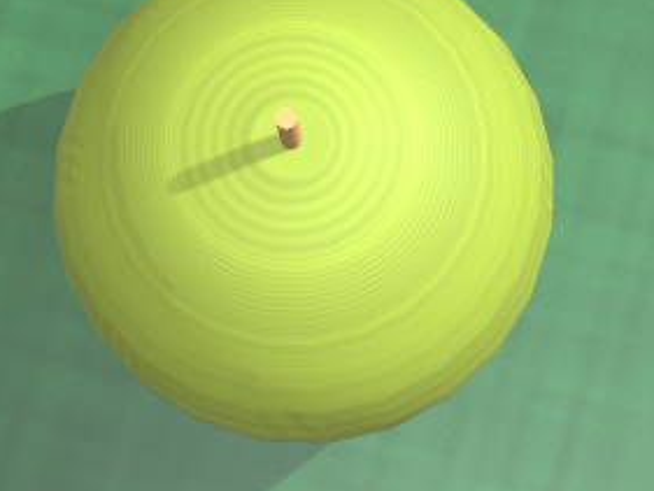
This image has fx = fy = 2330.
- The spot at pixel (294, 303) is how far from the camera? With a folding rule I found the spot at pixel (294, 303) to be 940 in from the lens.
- Roughly 10.9 in. The 940 in figure must have the wrong number or unit.
